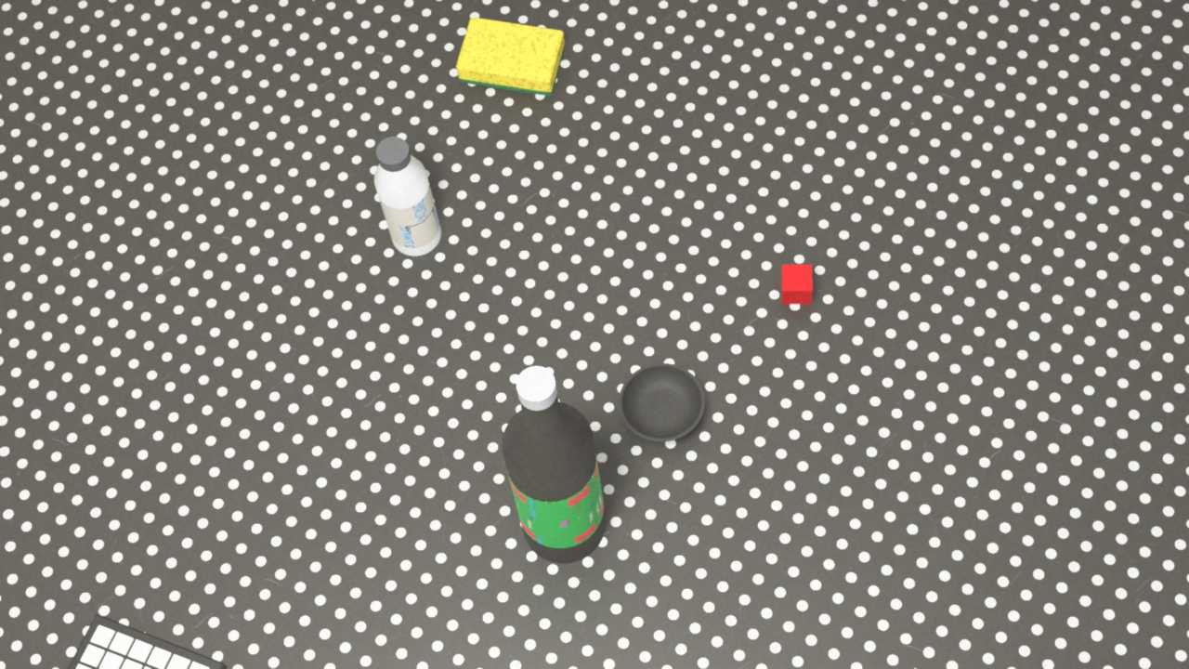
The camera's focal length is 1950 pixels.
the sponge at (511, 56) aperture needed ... 0.2 feet
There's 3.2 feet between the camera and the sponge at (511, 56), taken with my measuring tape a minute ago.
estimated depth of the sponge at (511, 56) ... 3.2 feet
